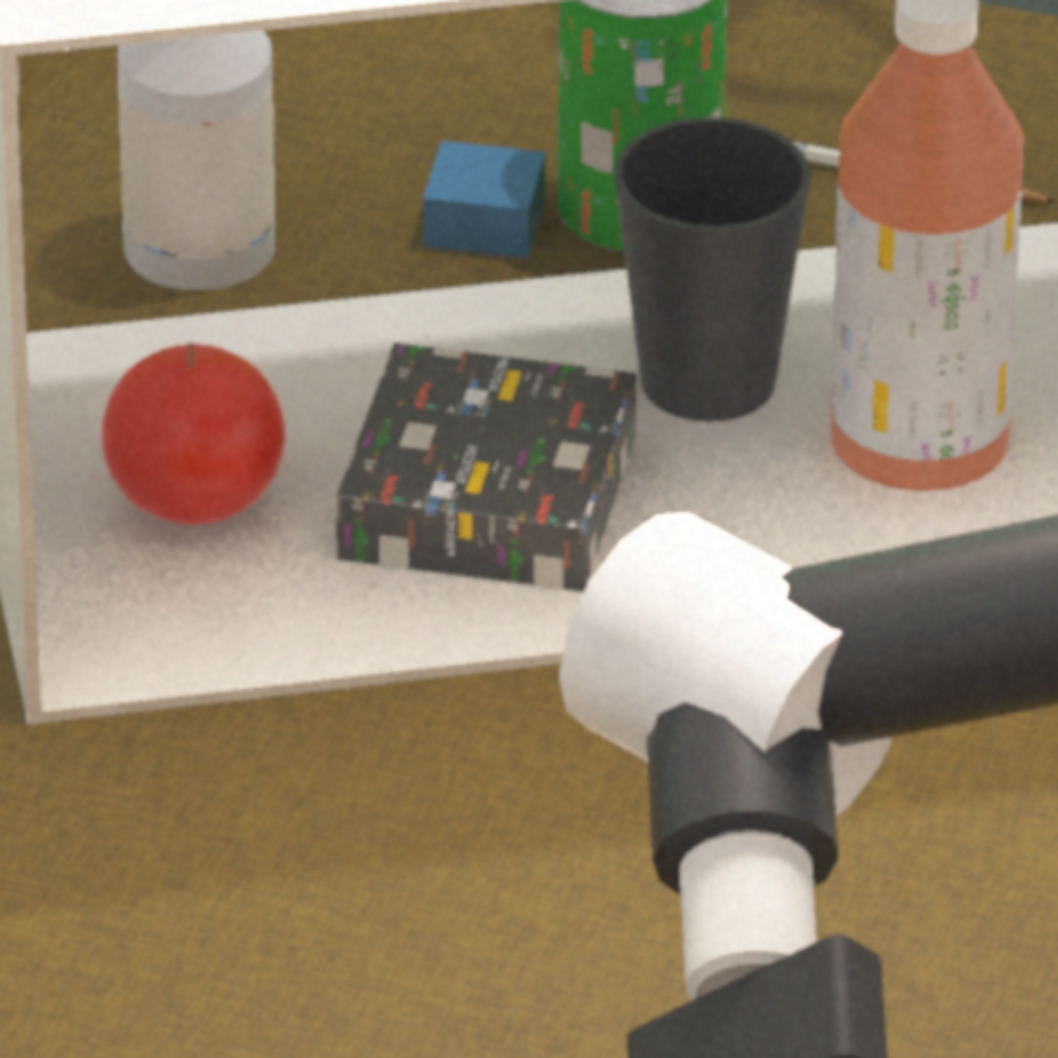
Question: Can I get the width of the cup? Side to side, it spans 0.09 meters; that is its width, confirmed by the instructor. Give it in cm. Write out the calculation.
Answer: Physical span ≈ 9.0 cm (your figure)
So the width is 9.0 cm.
